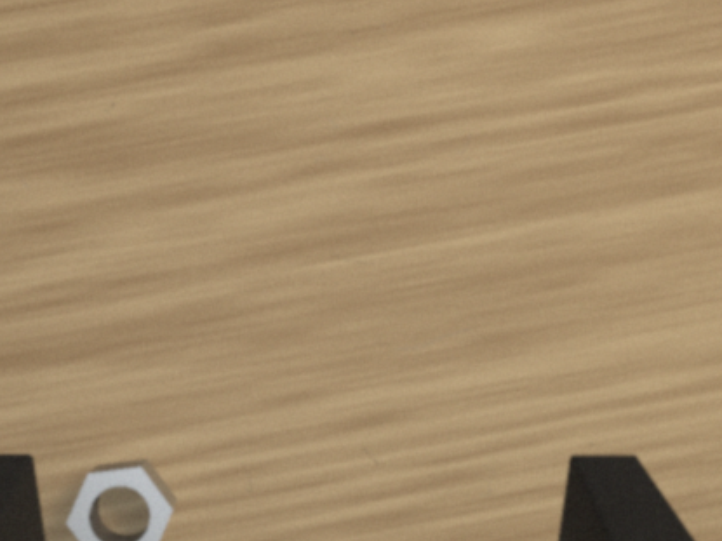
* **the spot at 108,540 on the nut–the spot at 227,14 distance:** 3.9 inches.
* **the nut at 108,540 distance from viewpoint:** 6 inches.
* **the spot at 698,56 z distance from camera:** 6.9 inches.
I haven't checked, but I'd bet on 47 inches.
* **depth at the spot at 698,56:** 6.9 inches.
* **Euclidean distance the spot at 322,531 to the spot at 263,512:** 0.4 inches.
